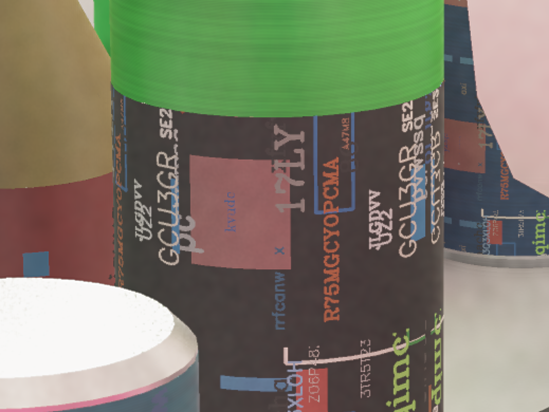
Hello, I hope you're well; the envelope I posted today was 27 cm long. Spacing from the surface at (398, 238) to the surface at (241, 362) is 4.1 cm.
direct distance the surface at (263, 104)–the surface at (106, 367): 13.2 cm.
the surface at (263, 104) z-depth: 69.9 cm.
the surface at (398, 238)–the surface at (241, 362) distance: 4.1 cm.
